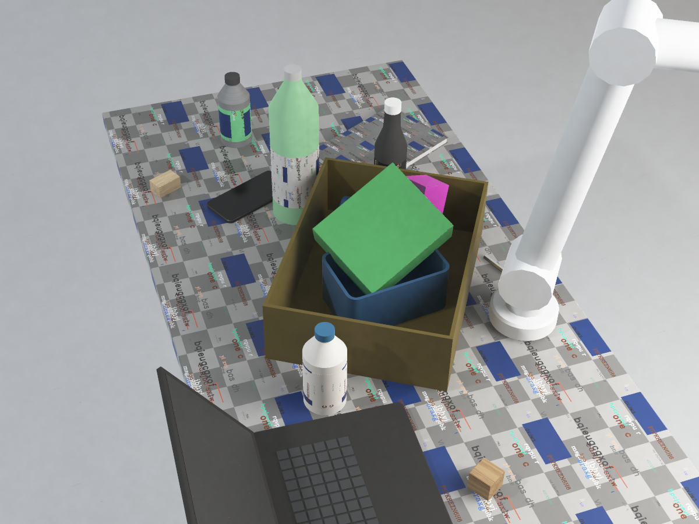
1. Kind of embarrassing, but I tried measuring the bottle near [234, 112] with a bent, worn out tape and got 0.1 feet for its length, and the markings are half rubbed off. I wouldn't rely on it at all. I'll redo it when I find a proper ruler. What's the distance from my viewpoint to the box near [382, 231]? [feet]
5.8 feet
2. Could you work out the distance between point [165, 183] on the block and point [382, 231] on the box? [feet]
1.6 feet
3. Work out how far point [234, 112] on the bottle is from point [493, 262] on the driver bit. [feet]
2 feet
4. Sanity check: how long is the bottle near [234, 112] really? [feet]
0.5 feet
